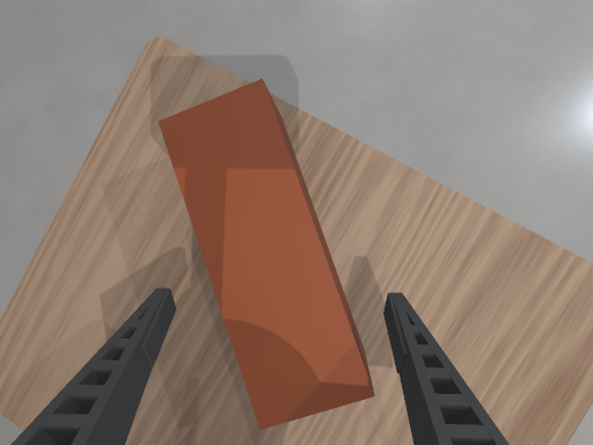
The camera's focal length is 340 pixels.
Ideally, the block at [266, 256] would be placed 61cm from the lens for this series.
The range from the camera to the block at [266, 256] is 14cm.
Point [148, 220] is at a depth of 20cm.
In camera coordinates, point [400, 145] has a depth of 19cm.
